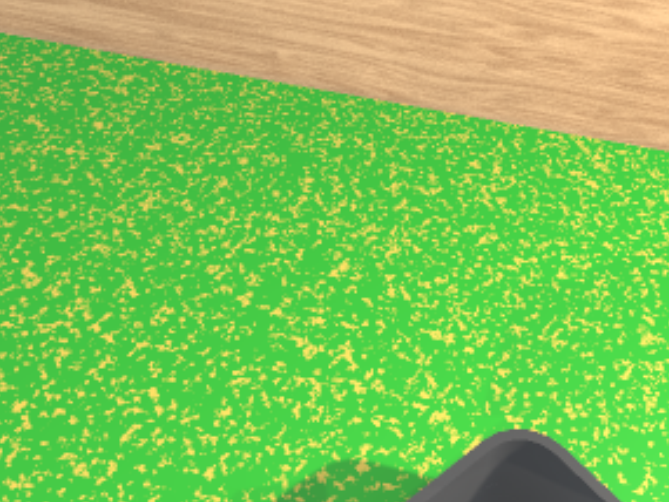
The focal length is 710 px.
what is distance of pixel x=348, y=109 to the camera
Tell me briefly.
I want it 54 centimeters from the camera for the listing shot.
The distance between the lens and pixel x=348, y=109 is 47.1 centimeters.
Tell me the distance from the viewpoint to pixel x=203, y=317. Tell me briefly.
Pixel x=203, y=317 is at a depth of 35.7 centimeters.
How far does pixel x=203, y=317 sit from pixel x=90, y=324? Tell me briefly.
Going straight from pixel x=90, y=324 to pixel x=203, y=317 covers 5 centimeters.
